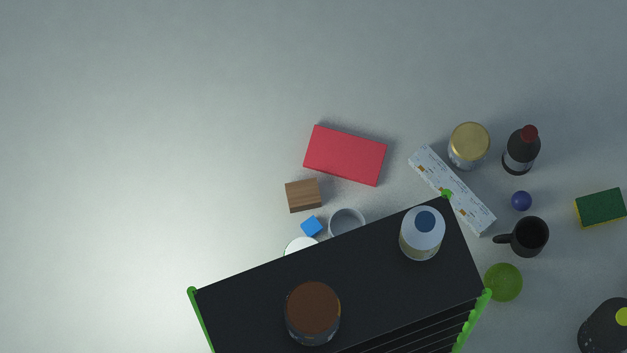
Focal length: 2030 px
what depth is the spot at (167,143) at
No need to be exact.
I'd estimate 3.9 m.

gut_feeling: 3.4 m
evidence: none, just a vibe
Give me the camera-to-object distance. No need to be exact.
The depth is 3.9 m.

